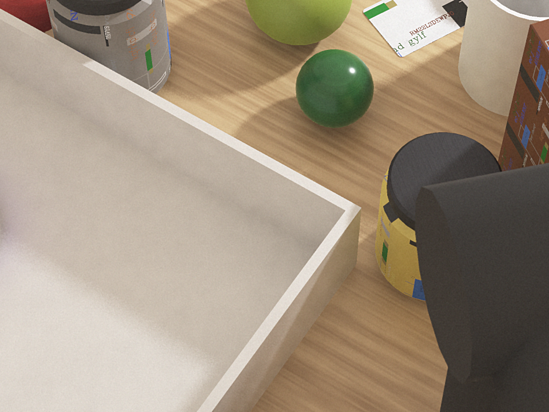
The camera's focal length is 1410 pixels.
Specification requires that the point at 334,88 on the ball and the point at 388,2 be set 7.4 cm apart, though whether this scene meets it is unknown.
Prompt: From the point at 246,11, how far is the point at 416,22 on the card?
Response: 13.1 cm.

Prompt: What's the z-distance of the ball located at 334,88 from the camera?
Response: 99.4 cm.

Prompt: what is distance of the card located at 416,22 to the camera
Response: 108.9 cm.

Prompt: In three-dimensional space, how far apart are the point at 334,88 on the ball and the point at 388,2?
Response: 13.7 cm.

